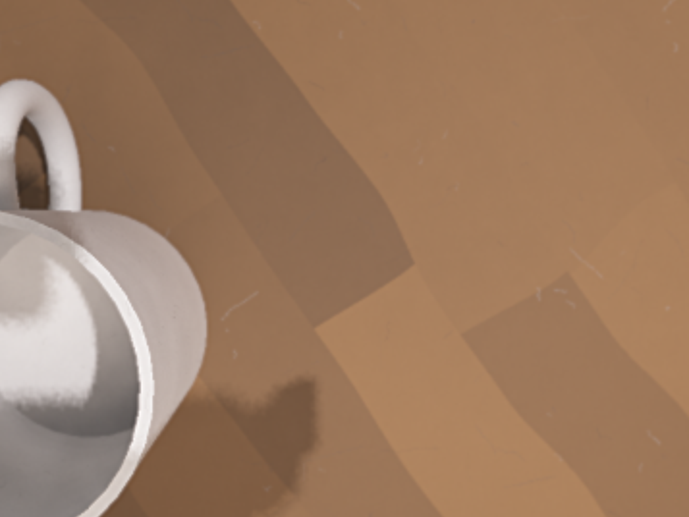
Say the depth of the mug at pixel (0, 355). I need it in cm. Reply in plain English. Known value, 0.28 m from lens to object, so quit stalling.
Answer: Depth: 28 cm.
